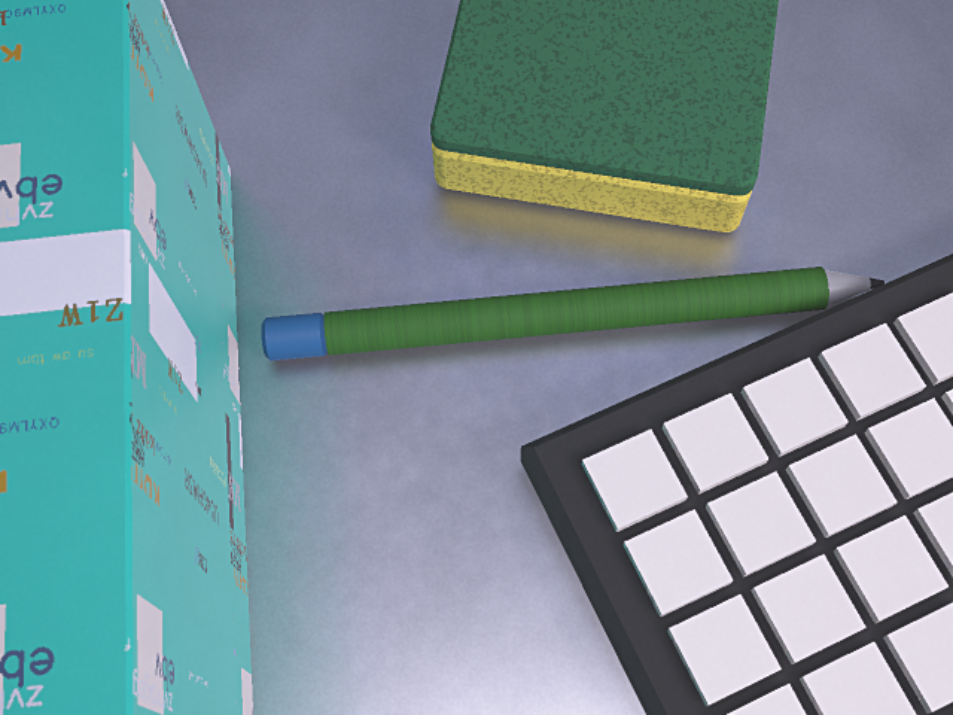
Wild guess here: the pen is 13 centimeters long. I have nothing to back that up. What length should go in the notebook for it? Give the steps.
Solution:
Distance from the camera ≈ 27.4 cm
Edge pixels: (263, 339), (883, 282)
Size in the image = √((883 − 263)² + (339 − 282)²) = 623 px
Focal length ≈ 1210 px
Actual size = distance from the camera × size in the image ÷ focal length = 27.4 × 623 ÷ 1210 = 14.1 cm
